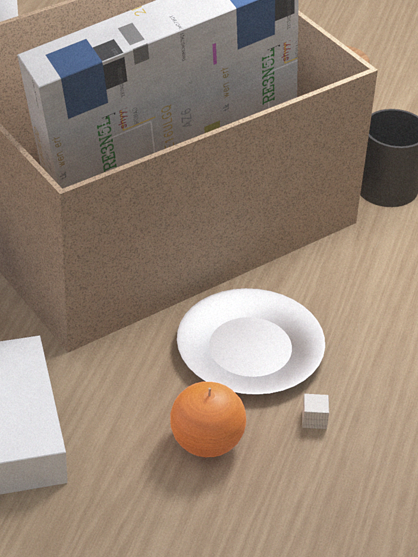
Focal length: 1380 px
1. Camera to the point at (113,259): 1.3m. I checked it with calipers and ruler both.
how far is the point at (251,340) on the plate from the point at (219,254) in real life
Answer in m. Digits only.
0.1
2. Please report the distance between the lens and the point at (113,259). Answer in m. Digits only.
1.3
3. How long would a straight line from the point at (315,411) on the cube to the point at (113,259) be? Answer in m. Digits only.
0.24
